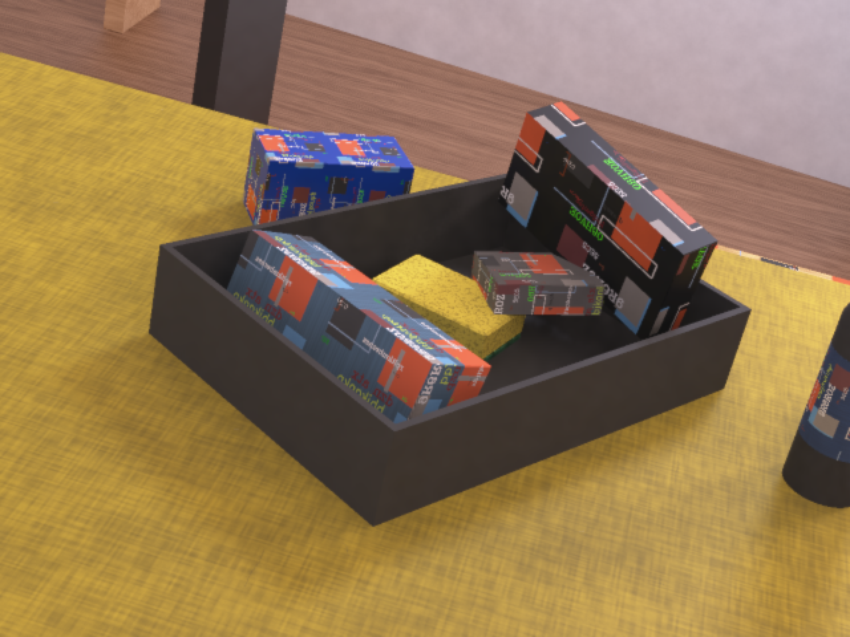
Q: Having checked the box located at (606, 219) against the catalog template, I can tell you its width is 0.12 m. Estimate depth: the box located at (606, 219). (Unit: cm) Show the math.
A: True size = 12.0 cm (given)
Edges: (567, 259), (643, 174)
Size in the image = √((643 - 567)² + (259 - 174)²) = 114 px
Focal length ≈ 1530 px
Depth = focal length · true size / size in the image = 1530 · 12.0 / 114 = 161.1 cm
